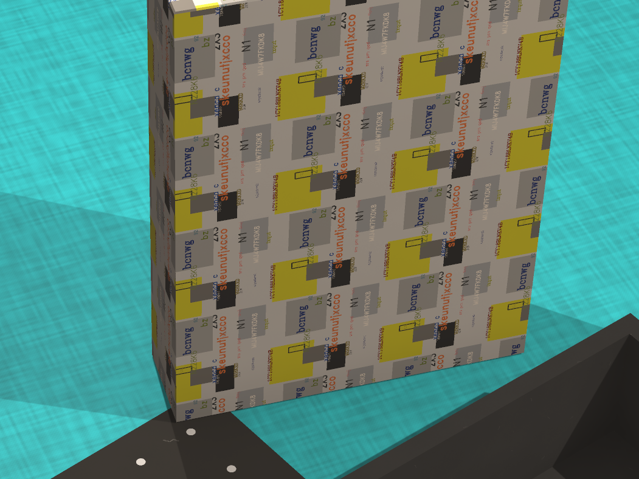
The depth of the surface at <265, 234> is 4.2 feet.
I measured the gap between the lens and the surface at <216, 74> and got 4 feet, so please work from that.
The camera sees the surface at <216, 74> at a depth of 4 feet.
